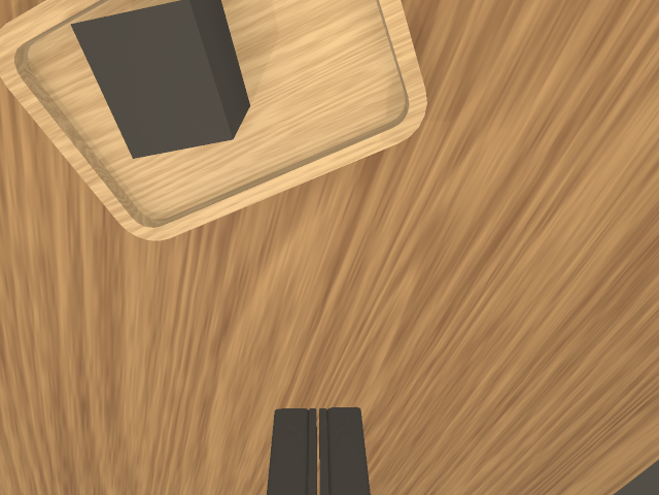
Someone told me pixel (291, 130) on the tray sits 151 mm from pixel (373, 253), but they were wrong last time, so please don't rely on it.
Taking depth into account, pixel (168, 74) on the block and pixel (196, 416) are 250 mm apart.
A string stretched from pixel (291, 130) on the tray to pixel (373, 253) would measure 81 mm.
